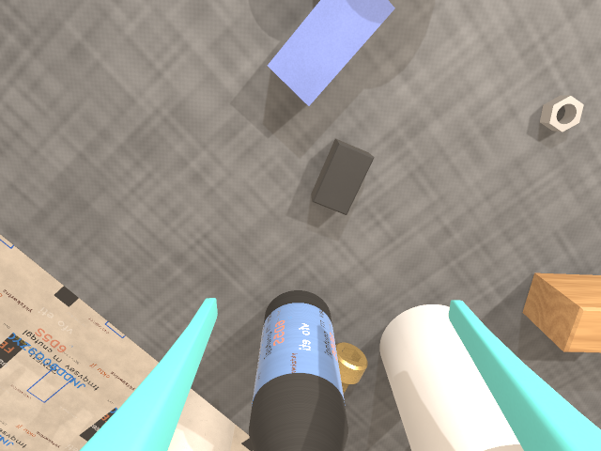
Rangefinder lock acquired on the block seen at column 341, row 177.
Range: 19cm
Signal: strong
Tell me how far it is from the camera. 19cm
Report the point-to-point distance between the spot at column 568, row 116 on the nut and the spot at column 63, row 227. 29.9cm
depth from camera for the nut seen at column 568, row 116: 19.4cm
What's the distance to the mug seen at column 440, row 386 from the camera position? 17.9cm
